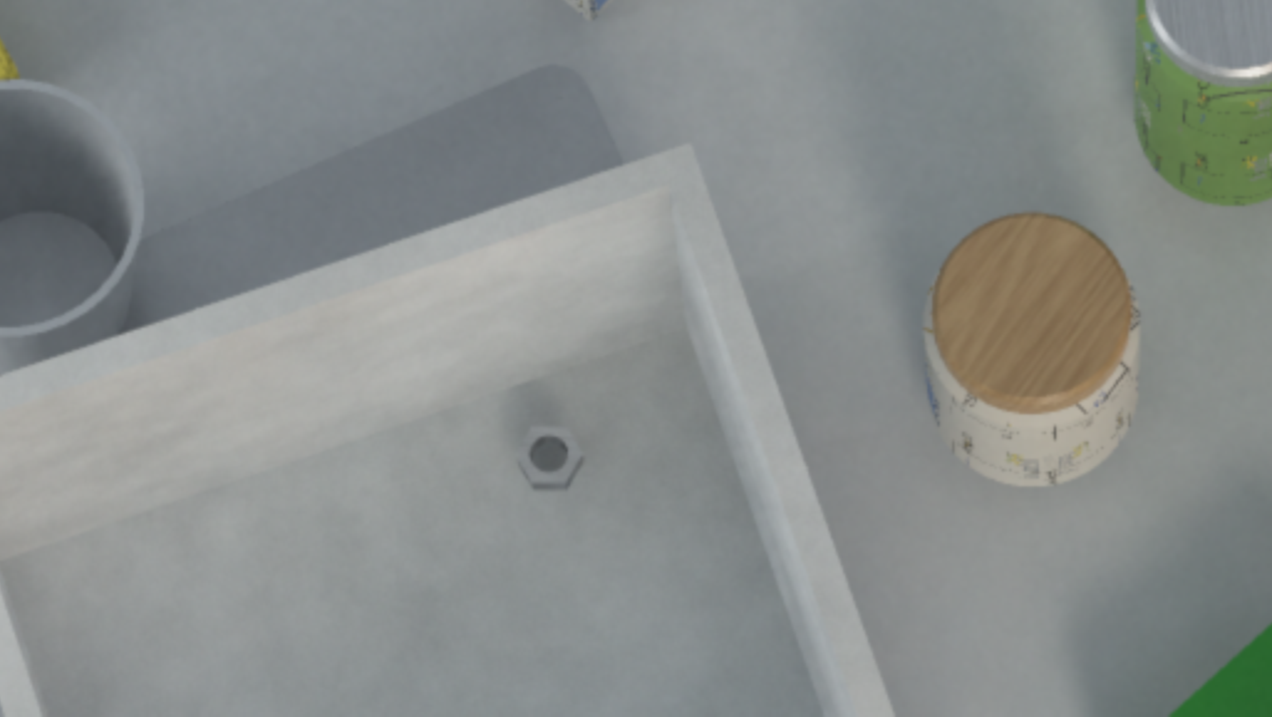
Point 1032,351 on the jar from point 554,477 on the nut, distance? about 0.6 feet
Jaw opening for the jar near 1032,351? about 0.2 feet
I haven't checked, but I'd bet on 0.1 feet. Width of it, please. about 0.2 feet
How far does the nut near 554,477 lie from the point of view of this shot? about 11.4 feet
